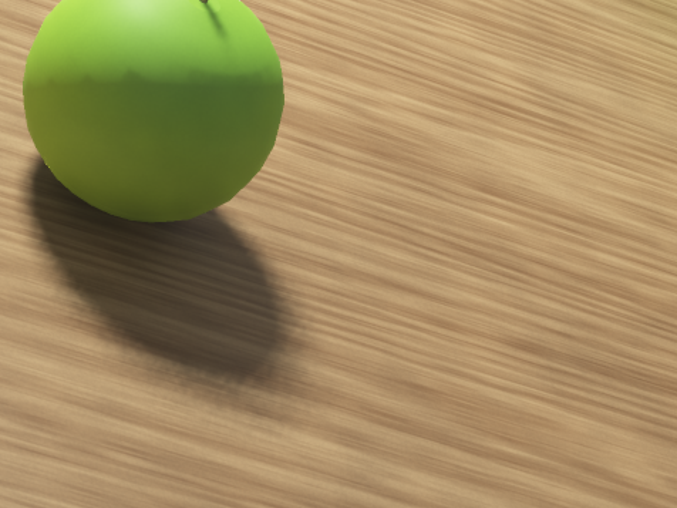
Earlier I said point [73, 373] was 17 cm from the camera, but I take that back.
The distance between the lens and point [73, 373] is 74.5 cm.
